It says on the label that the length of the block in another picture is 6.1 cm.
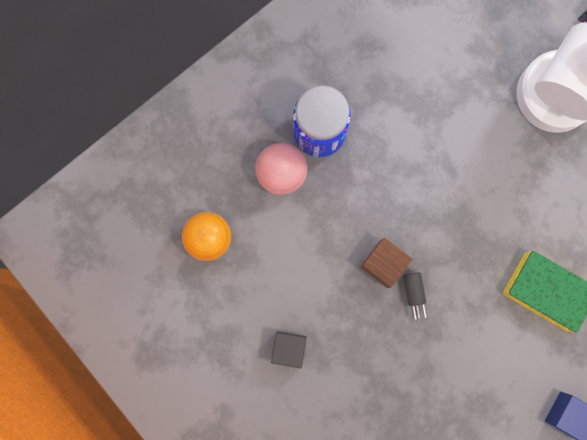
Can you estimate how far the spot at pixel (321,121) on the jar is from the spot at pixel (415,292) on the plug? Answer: 24.9 cm.
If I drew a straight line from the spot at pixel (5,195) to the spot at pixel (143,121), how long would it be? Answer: 81.3 cm.
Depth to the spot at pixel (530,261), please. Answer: 94.8 cm.
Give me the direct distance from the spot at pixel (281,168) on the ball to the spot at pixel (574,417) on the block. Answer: 47.2 cm.
